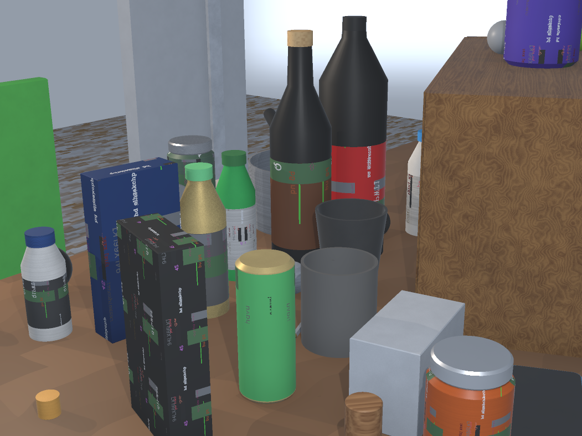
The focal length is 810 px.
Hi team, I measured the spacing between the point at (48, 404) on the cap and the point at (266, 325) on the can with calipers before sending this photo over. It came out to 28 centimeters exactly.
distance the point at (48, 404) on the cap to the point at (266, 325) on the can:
28 centimeters
